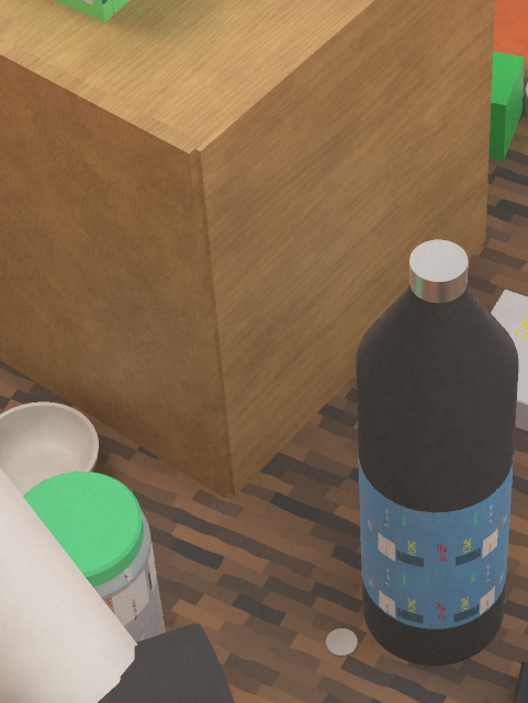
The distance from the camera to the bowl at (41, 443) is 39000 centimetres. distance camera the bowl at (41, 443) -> It looks closer to 139.3 centimetres, so I'd double-check that 39000 centimetres.
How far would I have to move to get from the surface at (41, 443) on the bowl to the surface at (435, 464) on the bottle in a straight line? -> 36.5 centimetres
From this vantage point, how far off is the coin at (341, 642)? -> 128 centimetres
